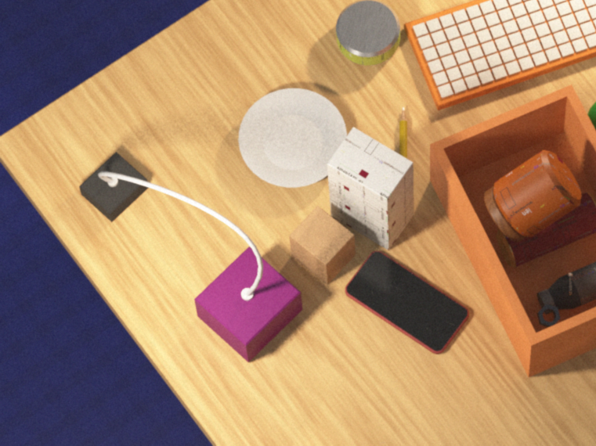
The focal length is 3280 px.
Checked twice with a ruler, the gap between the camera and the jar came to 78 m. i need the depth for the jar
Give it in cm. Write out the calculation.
78 m can't be right, so I'll go by the picture.
Physical size: about 11.6 cm
Edges: (494, 222), (570, 171)
Size in the image = sqrt((570 - 494)^2 + (222 - 171)^2) = 92 px
Distance = focal length * physical size / size in the image = 3280 * 11.6 / 92 = 413.6 cm
